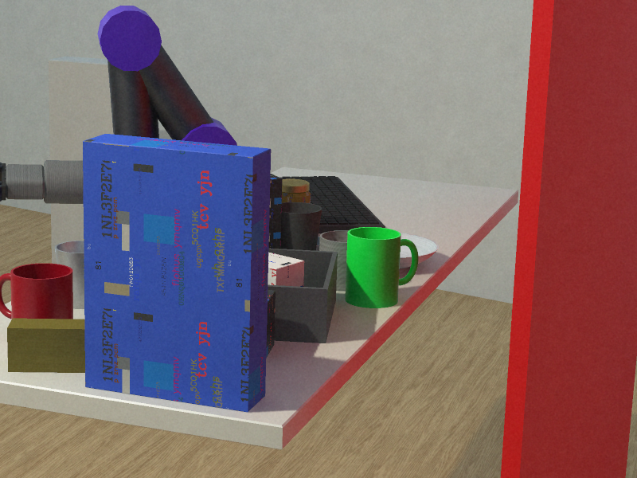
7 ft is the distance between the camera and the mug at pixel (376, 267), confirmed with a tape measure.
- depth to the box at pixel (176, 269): 5.5 ft
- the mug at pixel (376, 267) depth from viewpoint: 7 ft
